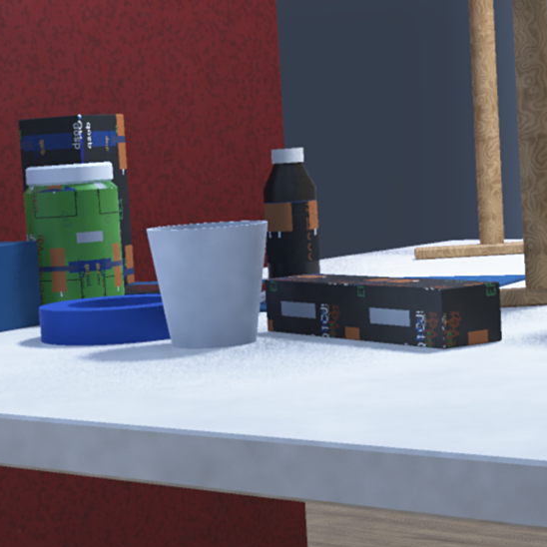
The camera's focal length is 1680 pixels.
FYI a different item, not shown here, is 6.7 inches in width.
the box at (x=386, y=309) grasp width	1.7 inches
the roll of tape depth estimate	45.1 inches
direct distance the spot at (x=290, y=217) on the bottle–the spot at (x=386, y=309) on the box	21.4 inches
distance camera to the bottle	62.1 inches
